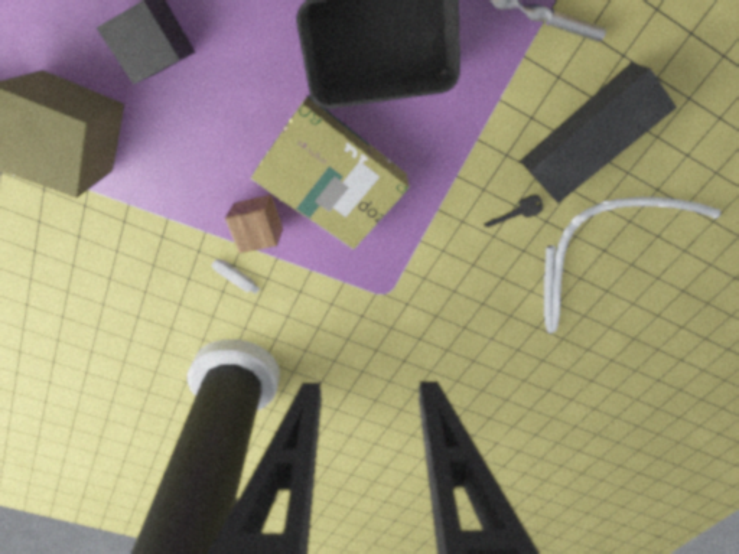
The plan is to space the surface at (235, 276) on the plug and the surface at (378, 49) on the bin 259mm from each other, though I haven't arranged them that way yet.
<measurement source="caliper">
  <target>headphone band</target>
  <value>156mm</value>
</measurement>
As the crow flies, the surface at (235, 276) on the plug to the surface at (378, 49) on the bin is 225mm.
